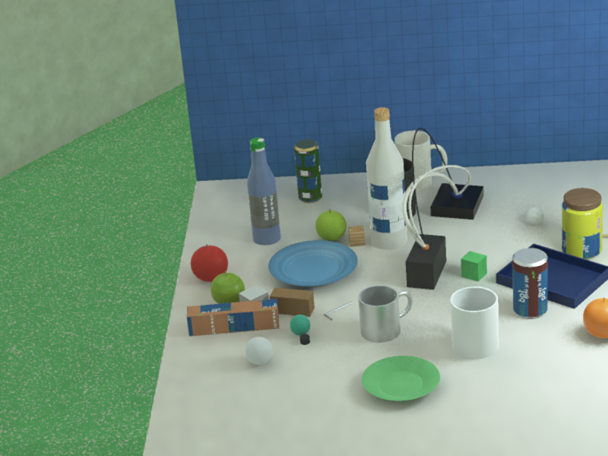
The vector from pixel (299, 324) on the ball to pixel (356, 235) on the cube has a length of 0.36 meters.
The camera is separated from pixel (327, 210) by 3.41 meters.
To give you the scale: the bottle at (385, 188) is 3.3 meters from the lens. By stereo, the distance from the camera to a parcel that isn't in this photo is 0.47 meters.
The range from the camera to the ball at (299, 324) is 3.09 meters.
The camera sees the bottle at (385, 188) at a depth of 3.3 meters.
